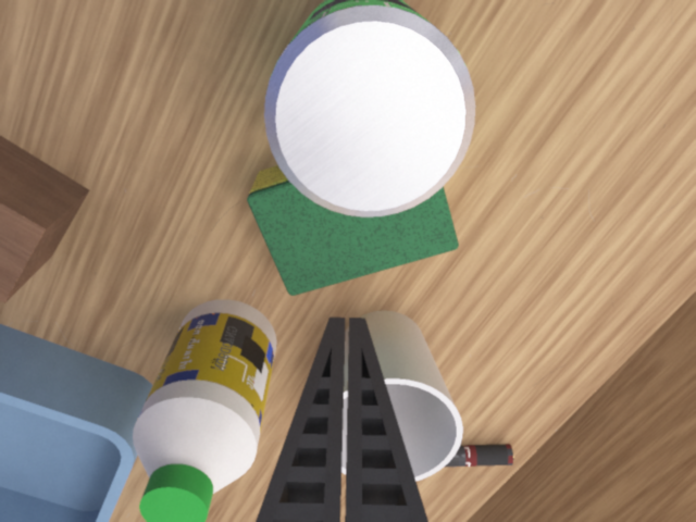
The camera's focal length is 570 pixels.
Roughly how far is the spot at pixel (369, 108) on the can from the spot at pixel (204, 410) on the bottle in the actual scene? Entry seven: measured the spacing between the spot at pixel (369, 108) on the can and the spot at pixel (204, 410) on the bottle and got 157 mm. 157 mm.
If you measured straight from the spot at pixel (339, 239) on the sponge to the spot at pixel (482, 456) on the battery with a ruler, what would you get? 191 mm.
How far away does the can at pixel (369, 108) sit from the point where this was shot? 159 mm.
